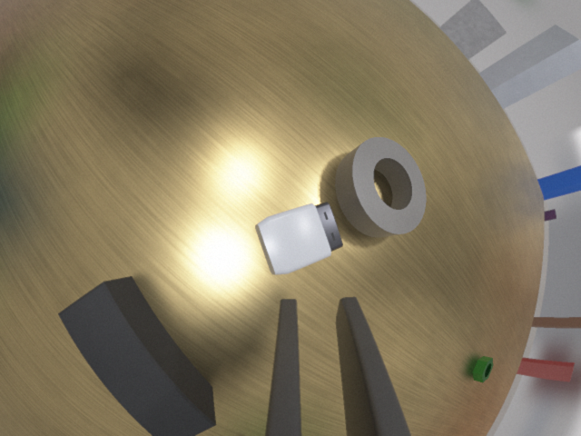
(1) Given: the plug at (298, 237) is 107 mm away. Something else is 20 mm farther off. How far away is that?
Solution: That would be 127 mm.
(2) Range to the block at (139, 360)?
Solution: The camera is 57 mm from the block at (139, 360).
